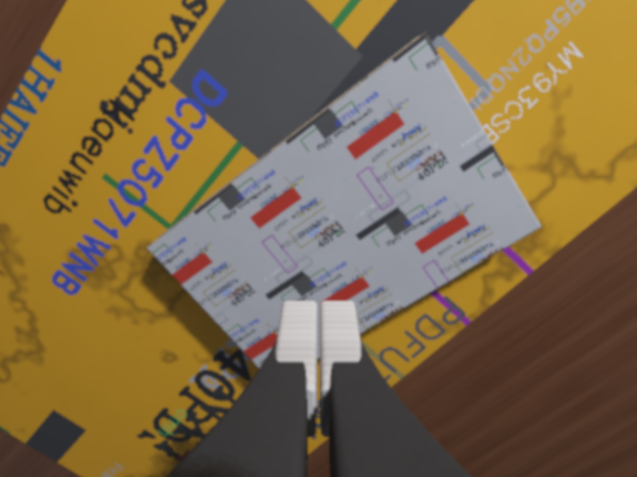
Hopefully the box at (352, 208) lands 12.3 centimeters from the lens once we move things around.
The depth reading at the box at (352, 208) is 18.5 centimeters.
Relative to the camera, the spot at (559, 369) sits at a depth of 23.8 centimeters.
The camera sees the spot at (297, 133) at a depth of 17.5 centimeters.
